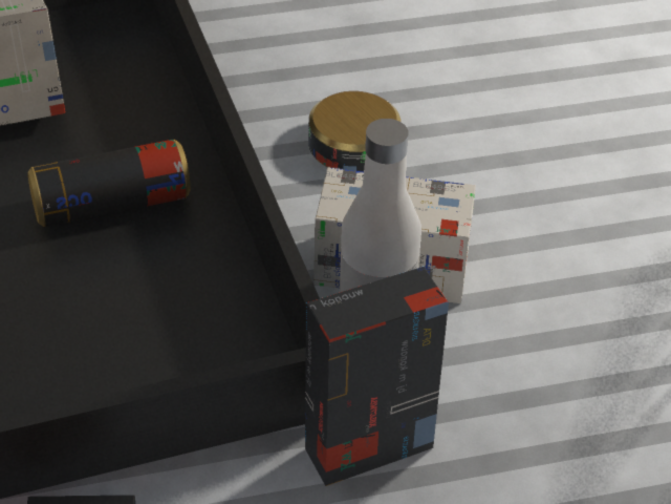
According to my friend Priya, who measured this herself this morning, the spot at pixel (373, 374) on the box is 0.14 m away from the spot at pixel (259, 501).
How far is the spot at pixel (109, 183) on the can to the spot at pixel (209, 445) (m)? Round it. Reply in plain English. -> It comes to 0.27 m.
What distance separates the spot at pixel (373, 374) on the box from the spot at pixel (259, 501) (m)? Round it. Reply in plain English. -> It's 0.14 m.
